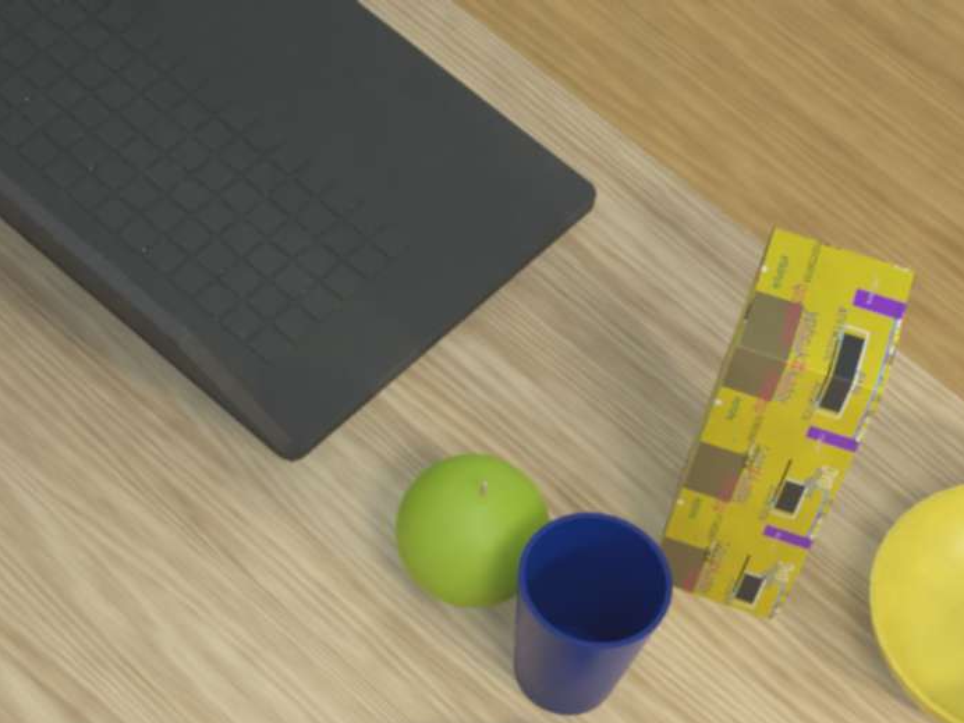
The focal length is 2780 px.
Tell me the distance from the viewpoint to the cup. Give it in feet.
4.4
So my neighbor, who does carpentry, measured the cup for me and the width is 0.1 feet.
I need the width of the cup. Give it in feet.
0.1
